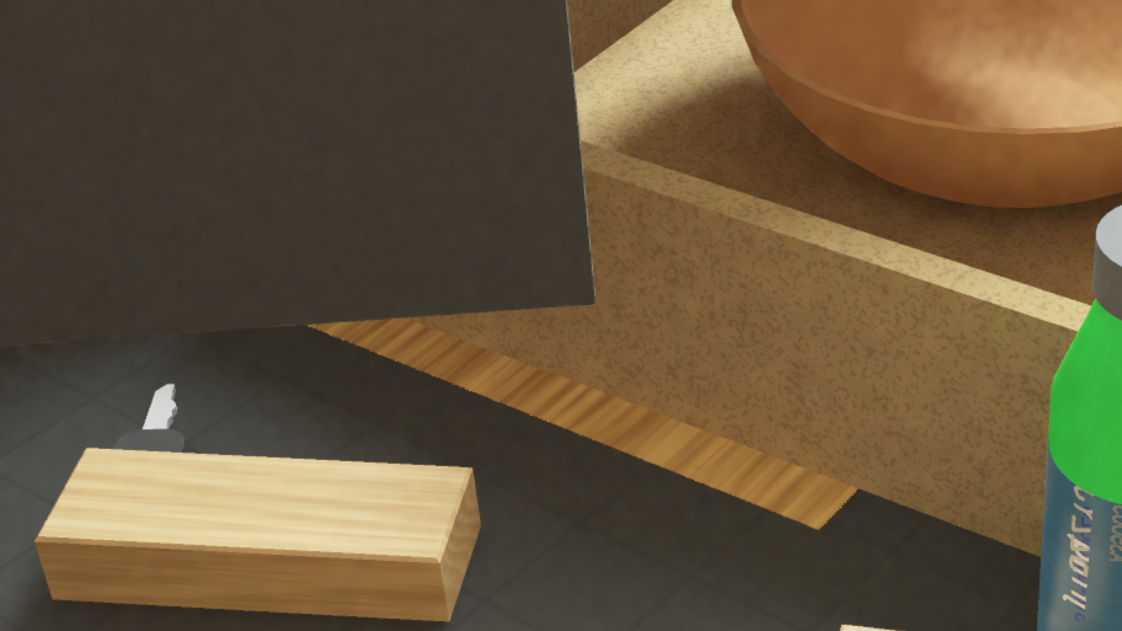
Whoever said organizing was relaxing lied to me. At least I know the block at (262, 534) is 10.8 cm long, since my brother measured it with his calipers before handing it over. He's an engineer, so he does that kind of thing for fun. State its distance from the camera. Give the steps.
True size = 10.8 cm (from the question)
Endpoints: (44, 523), (474, 545)
Apparent size = √((474 - 44)² + (545 - 523)²) = 431 px
Focal length ≈ 2320 px
Depth = focal length × true size / apparent size = 2320 × 10.8 / 431 = 58.1 cm
